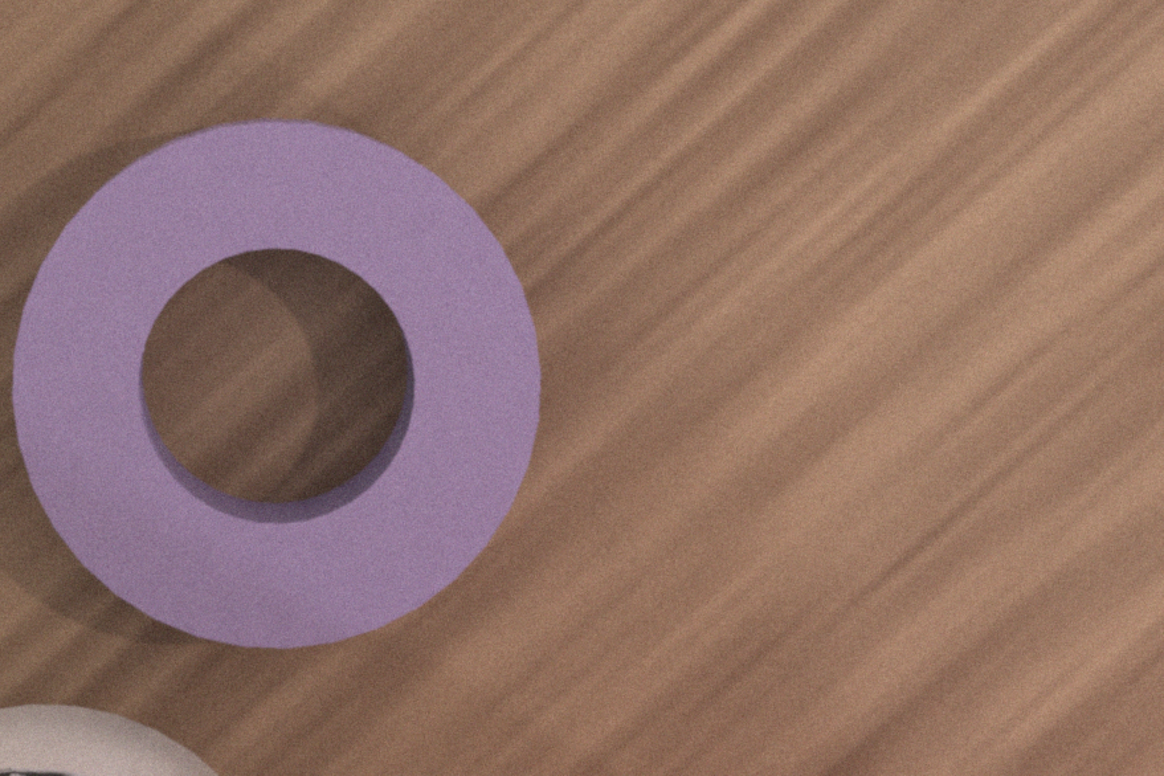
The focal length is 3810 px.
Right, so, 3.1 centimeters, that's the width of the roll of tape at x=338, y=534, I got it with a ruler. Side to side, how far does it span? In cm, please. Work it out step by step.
Actual span = 3.1 cm, as given
Answer: 3.1 cm
